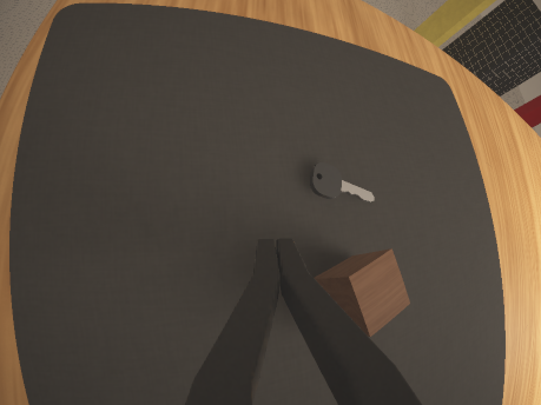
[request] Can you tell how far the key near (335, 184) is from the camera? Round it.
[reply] 18 cm.
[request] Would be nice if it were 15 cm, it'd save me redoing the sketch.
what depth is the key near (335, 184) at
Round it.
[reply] 18 cm.
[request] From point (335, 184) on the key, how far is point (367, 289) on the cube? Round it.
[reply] 7 cm.
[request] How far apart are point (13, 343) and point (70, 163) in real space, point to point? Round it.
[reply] 9 cm.
